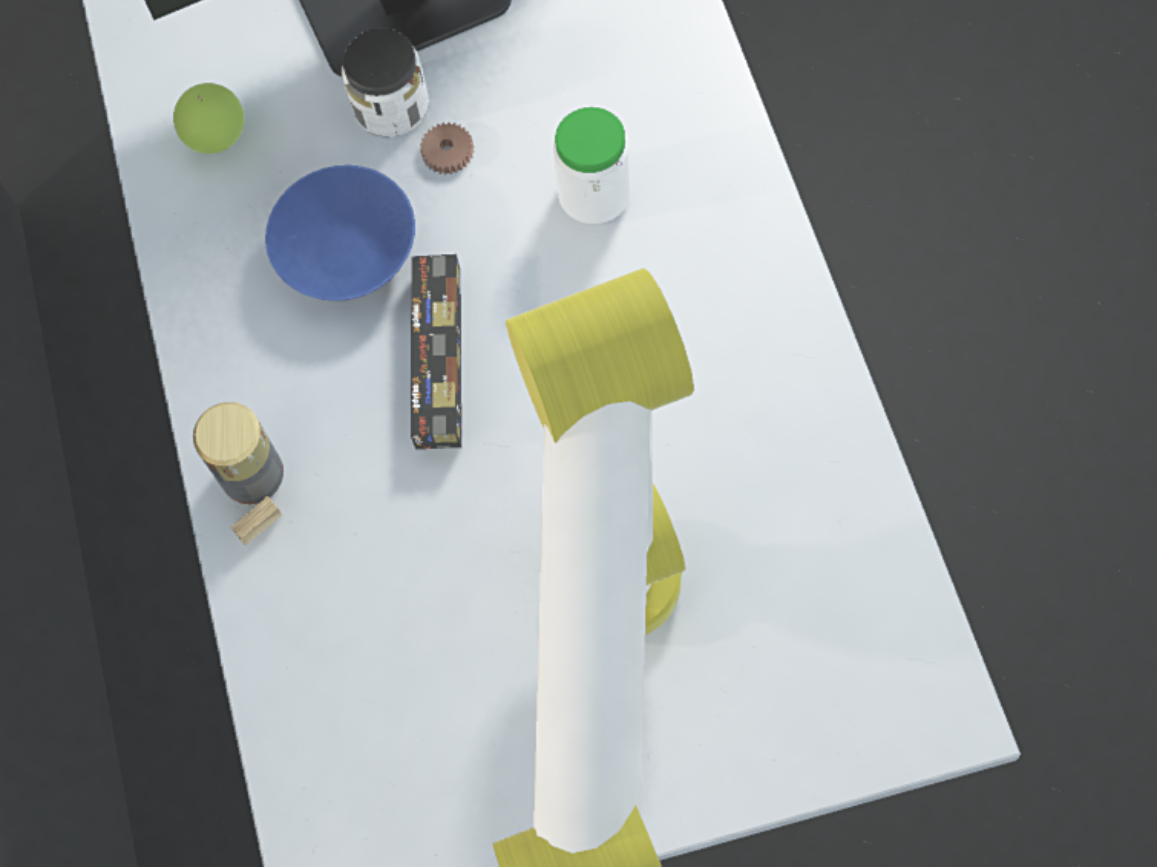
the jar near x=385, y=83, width 0.08 metres
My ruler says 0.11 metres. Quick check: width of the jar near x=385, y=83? 0.11 metres
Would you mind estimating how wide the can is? 0.09 metres
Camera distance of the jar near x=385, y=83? 2.51 metres
